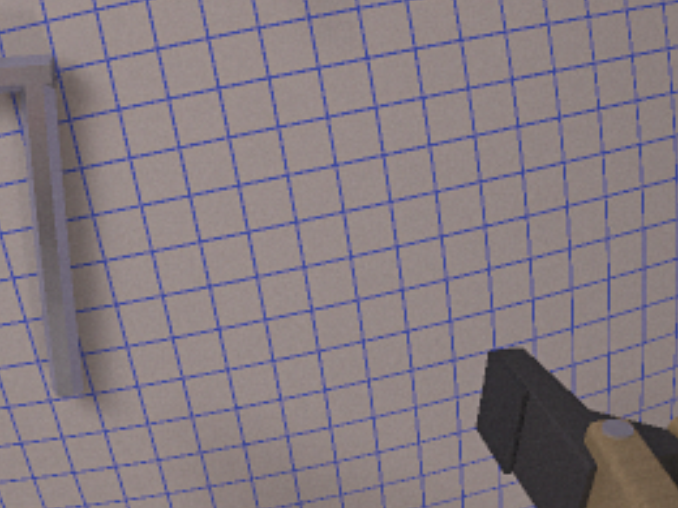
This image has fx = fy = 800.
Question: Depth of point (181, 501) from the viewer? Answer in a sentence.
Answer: I'd say 174 mm.

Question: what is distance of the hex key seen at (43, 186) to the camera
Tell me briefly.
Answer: Somewhere near 139 mm.

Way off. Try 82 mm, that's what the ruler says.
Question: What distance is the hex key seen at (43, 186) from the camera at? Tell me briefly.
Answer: Based on your figure, 82 mm.

